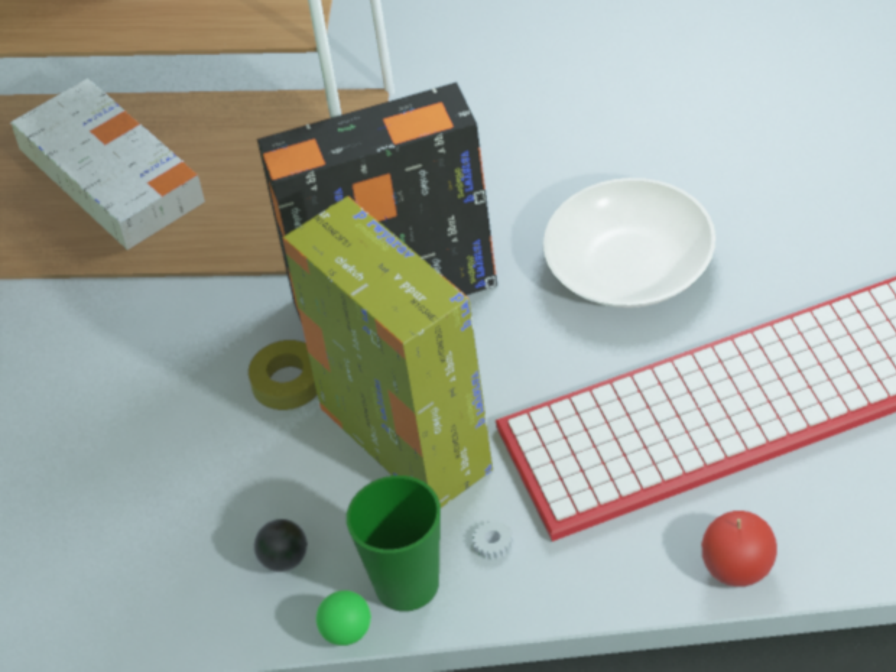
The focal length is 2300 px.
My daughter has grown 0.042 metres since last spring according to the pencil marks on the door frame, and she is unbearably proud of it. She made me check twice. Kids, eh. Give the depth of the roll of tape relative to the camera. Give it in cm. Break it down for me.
Actual size ≈ 5.4 cm
Edges: (250, 382), (312, 369)
Size in pixels = √((312 − 250)² + (382 − 369)²) = 63 px
Distance from the camera = focal length × actual size / size in pixels = 2300 × 5.4 / 63 = 197.1 cm
